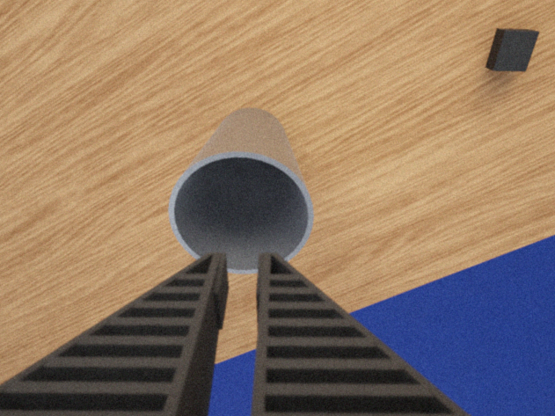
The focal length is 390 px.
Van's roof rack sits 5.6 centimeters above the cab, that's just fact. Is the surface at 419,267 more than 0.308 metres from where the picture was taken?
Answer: yes
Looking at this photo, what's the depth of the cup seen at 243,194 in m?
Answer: approximately 0.291 metres
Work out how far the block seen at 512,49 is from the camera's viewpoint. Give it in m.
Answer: approximately 0.262 metres
